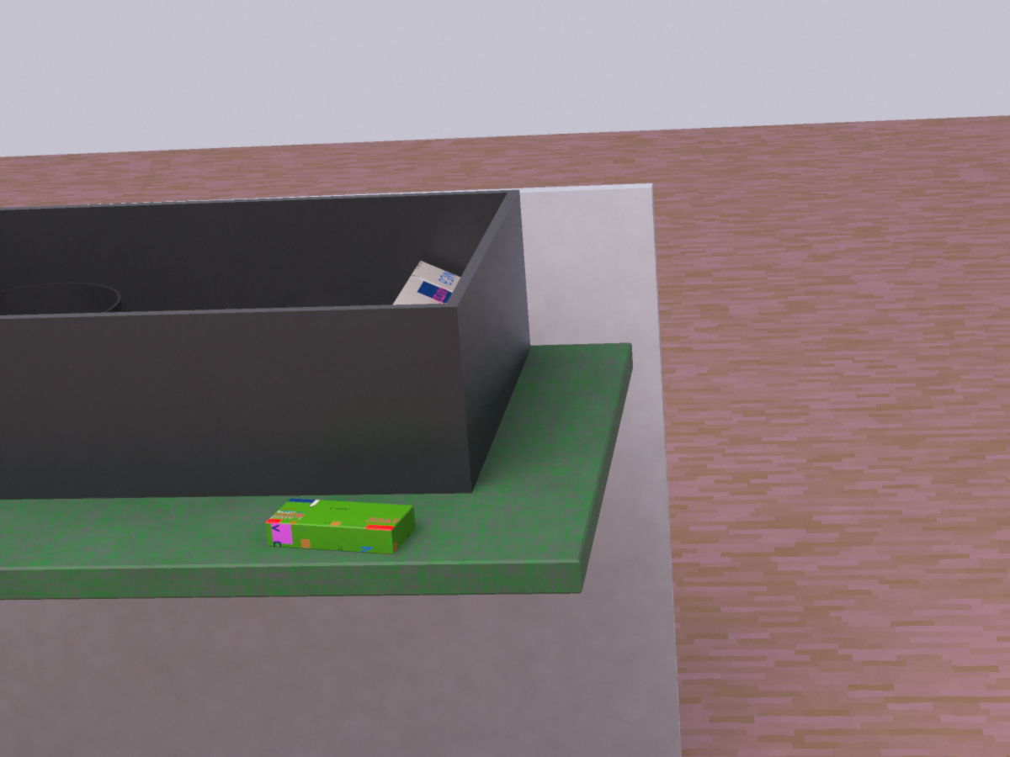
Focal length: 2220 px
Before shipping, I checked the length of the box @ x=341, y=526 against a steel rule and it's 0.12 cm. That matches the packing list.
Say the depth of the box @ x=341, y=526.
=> 1.82 m
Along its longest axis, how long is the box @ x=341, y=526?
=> Roughly 0.12 m. The 0.12 cm figure must have the wrong number or unit.
